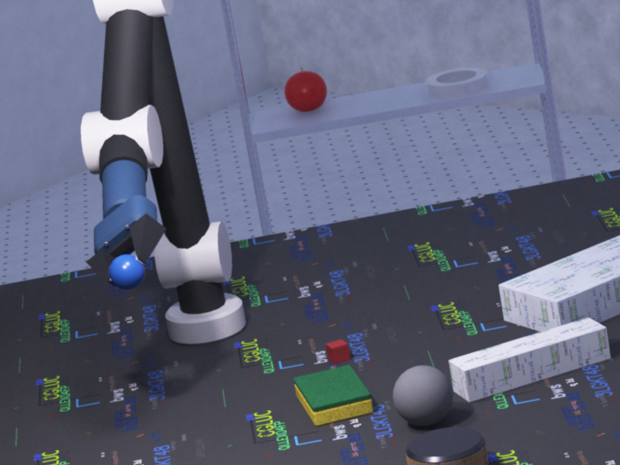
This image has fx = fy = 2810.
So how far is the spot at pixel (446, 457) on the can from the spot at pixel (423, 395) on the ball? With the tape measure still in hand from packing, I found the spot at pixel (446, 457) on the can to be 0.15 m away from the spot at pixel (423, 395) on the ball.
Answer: 0.15 m
